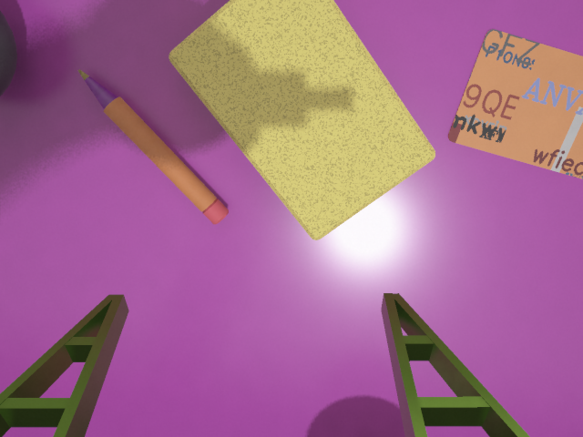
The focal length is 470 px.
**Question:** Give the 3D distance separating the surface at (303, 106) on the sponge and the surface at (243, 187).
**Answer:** Approximately 0.058 meters.

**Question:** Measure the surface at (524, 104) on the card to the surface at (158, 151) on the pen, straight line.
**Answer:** Approximately 0.178 meters.

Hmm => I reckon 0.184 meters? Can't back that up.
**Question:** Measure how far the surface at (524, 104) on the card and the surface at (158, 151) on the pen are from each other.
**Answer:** Approximately 0.178 meters.

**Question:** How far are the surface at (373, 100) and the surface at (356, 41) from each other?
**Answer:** Approximately 0.025 meters.

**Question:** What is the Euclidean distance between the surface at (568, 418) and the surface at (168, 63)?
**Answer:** Approximately 0.305 meters.

